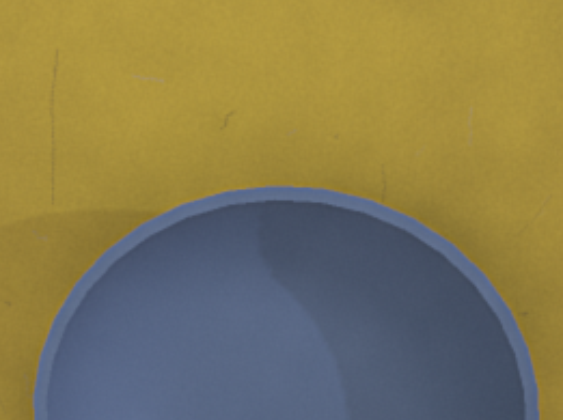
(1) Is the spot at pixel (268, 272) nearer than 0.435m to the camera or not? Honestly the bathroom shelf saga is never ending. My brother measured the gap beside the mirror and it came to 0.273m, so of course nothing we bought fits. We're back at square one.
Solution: Yes.
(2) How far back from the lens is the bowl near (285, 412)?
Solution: 0.265m.
